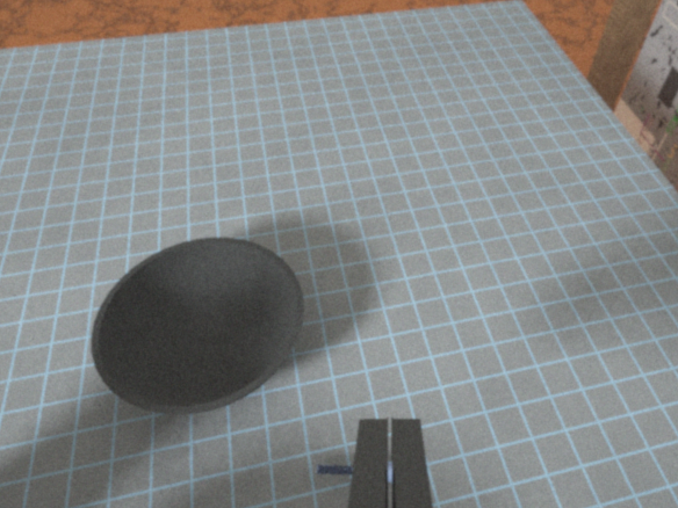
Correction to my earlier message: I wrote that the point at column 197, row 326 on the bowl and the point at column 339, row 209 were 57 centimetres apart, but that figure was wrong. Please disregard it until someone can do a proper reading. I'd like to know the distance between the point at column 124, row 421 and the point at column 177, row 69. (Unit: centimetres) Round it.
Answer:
27 centimetres.
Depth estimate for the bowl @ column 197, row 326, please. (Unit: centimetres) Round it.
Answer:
26 centimetres.
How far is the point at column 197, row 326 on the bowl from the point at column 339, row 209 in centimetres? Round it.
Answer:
10 centimetres.
